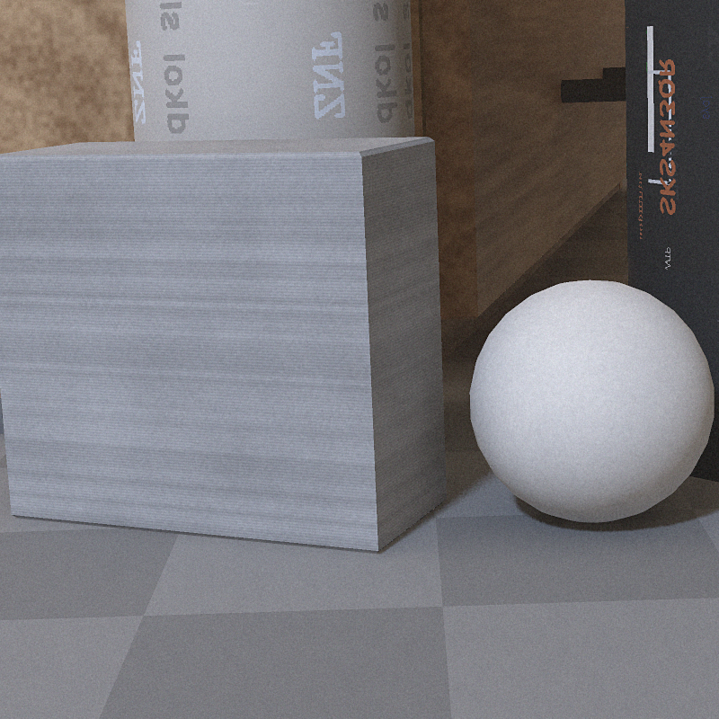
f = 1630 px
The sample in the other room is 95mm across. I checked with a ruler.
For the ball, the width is 41mm.
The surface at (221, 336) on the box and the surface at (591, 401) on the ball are 64mm apart.
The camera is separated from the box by 282mm.
